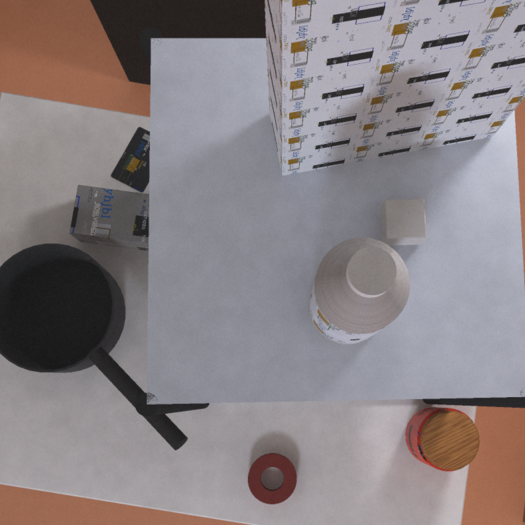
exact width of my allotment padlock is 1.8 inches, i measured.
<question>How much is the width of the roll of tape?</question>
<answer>2.6 inches</answer>
